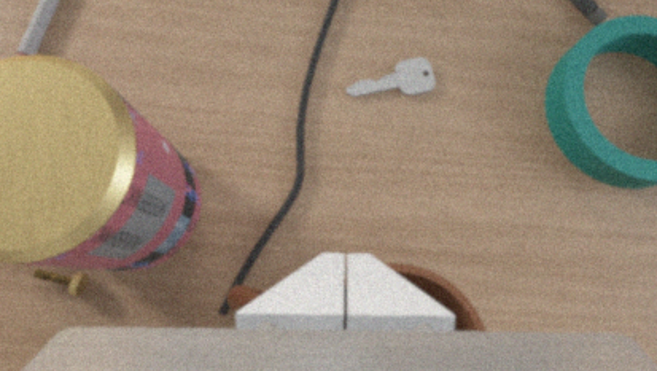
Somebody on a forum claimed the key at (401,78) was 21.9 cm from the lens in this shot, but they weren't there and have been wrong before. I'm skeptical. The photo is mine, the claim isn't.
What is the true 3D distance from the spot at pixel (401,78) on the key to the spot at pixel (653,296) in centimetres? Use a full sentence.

The direct distance between the spot at pixel (401,78) on the key and the spot at pixel (653,296) works out to 19 centimeters.

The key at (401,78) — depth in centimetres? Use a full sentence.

In camera coordinates, the key at (401,78) has a depth of 29.2 centimeters.

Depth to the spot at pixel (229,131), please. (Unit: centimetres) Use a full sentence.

The depth at the spot at pixel (229,131) is 28.7 centimeters.

